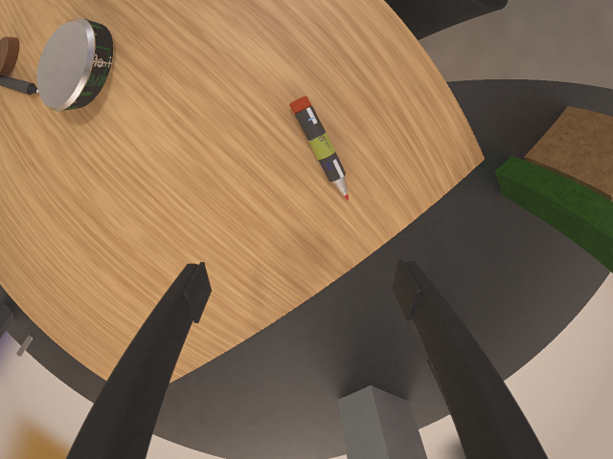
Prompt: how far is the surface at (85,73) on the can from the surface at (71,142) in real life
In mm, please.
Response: Straight line: 90 mm.

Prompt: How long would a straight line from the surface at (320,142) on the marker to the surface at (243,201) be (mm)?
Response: Estimated: 81 mm.

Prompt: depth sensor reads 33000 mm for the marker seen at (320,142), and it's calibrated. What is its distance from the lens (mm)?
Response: It looks closer to 171 mm, so I'd double-check that 33000 mm.

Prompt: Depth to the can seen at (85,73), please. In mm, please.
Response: It's about 108 mm away.

